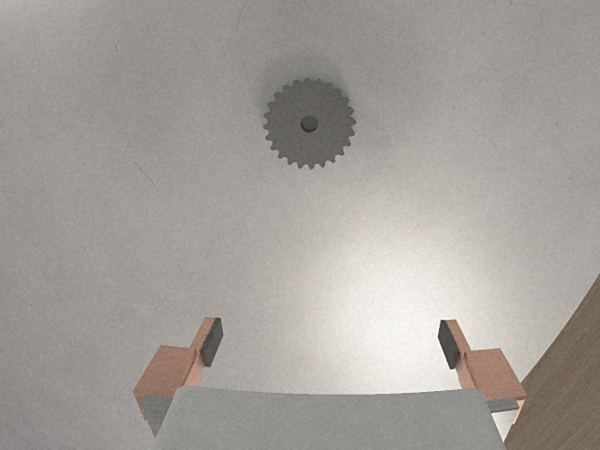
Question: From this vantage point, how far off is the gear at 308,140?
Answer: About 7.8 inches.

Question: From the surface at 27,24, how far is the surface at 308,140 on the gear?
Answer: About 8.7 inches.

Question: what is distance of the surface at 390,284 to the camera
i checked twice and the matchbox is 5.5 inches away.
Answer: About 9.6 inches.

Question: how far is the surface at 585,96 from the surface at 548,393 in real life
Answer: About 74.6 inches.

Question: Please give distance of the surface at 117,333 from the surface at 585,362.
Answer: About 78.3 inches.

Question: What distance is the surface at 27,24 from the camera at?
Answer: About 7.5 inches.

